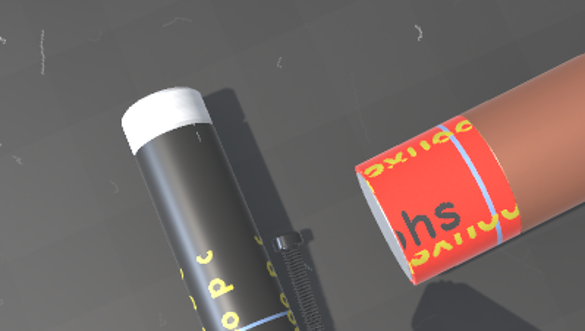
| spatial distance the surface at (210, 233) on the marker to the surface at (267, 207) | 0.8 in |
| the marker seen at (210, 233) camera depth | 6.7 in |
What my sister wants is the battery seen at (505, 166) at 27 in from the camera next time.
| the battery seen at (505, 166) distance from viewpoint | 6.3 in |
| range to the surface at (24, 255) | 7.5 in |
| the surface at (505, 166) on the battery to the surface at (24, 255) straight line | 4.1 in |
